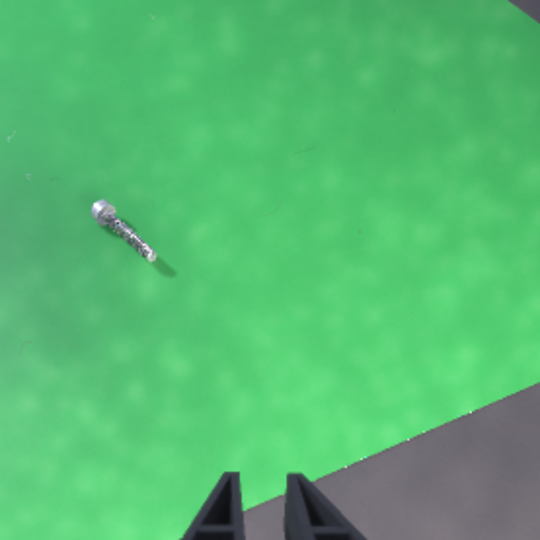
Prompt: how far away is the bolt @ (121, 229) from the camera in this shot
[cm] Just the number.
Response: 25.9

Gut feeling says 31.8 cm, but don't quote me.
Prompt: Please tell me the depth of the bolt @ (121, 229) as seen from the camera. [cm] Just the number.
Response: 25.9

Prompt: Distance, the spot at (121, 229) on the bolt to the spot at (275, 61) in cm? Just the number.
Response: 15

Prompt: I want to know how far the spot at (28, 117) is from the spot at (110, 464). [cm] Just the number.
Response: 19.3

